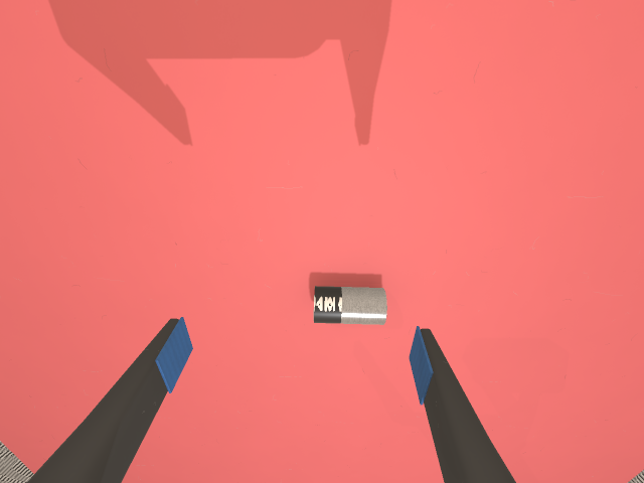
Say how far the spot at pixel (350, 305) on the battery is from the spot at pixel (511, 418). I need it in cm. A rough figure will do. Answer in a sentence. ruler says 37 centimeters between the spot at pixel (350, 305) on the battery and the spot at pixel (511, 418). A string stretched from the spot at pixel (350, 305) on the battery to the spot at pixel (511, 418) would measure 37 centimeters.
